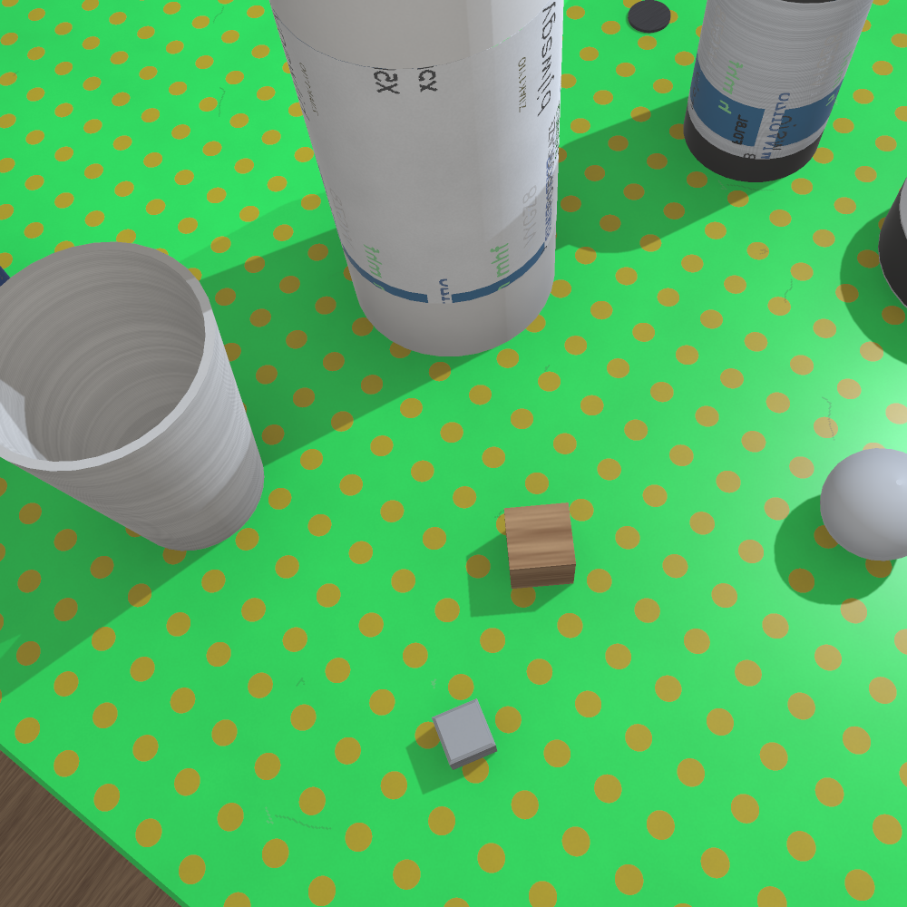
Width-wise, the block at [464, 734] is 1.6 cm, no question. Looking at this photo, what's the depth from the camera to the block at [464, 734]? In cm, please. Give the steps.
Physical span ~ 1.6 cm (as stated)
Edge pixels: (441, 743), (487, 725)
Apparent span = sqrt((487 - 441)**2 + (743 - 725)**2) = 49 px
Focal length ~ 970 px
Distance from the camera = focal length * physical span / apparent span = 970 * 1.6 / 49 = 31.7 cm
